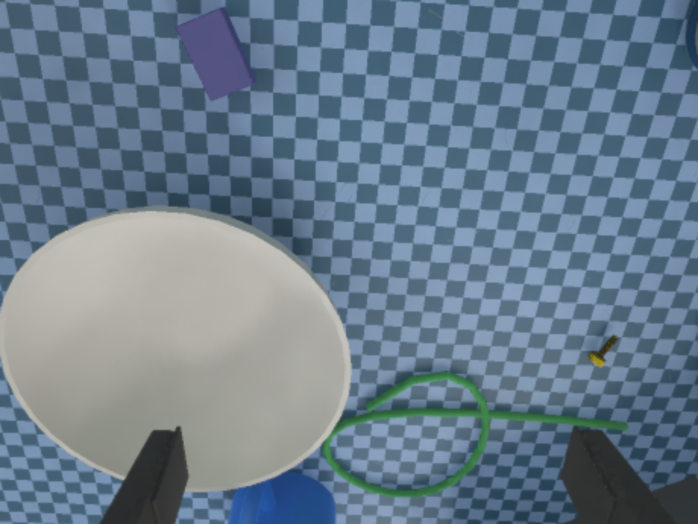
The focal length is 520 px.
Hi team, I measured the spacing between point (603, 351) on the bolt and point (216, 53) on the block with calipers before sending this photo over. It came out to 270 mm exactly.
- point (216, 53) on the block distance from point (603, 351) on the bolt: 270 mm
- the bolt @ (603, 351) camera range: 314 mm
